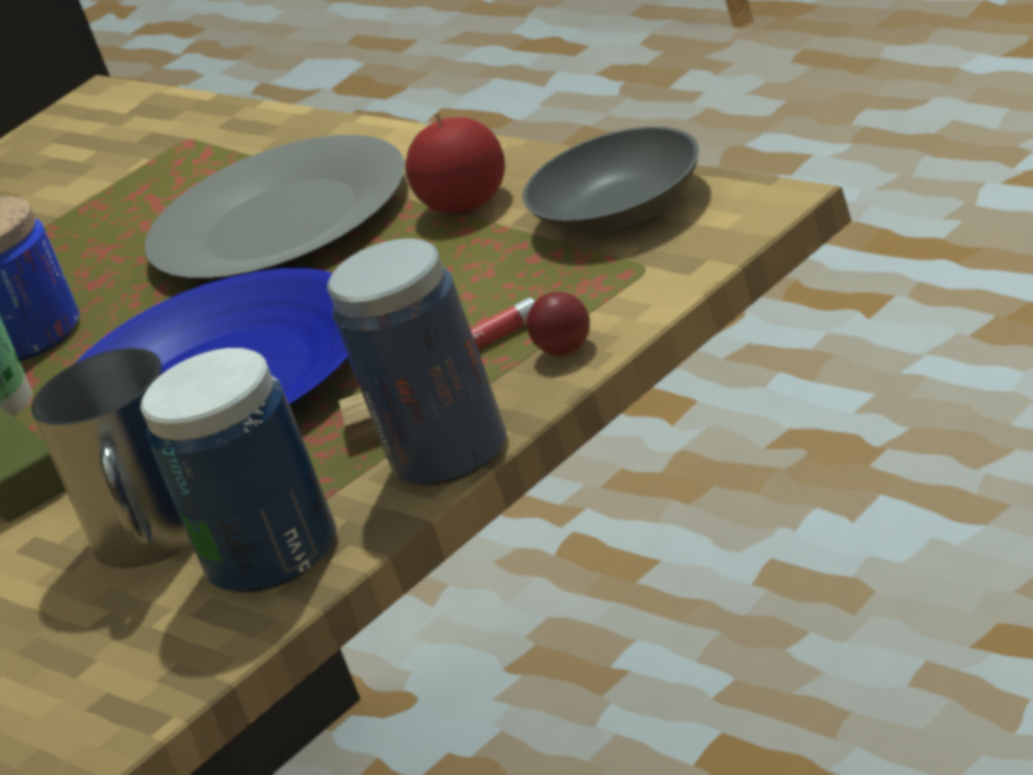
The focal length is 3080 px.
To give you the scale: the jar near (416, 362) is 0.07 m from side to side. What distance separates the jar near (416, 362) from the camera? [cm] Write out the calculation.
Actual span = 7.0 cm (as stated)
Edges: (359, 384), (474, 341)
Apparent span = sqrt((474 - 359)**2 + (384 - 341)**2) = 123 px
Depth = focal length * actual span / apparent span = 3080 * 7.0 / 123 = 175.3 cm
